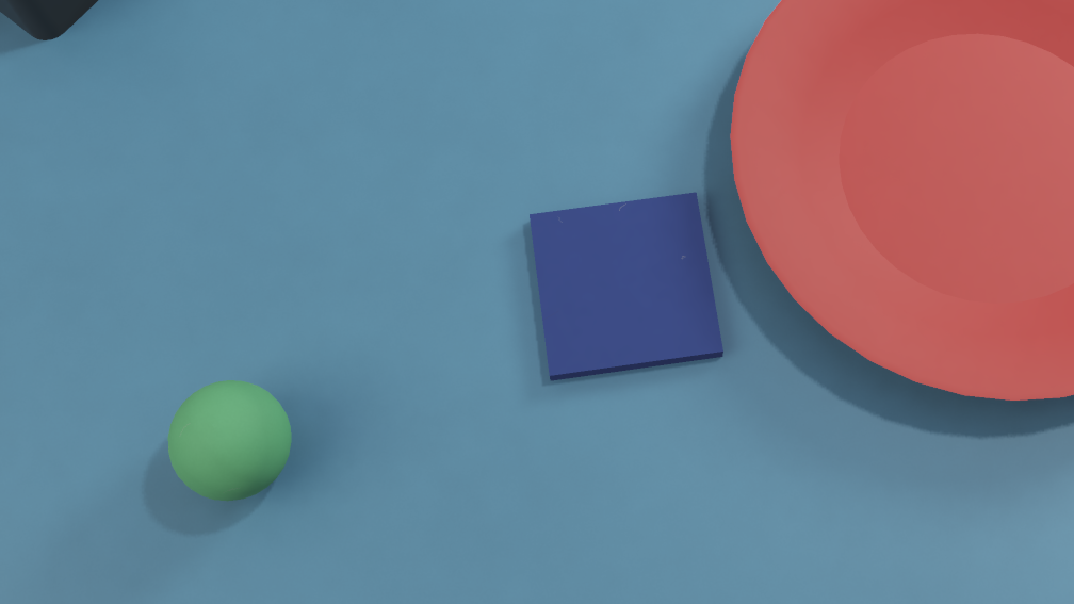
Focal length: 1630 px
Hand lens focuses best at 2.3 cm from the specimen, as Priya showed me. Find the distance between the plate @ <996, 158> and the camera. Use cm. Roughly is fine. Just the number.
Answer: 65
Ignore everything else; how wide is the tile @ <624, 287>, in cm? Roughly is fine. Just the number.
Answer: 7
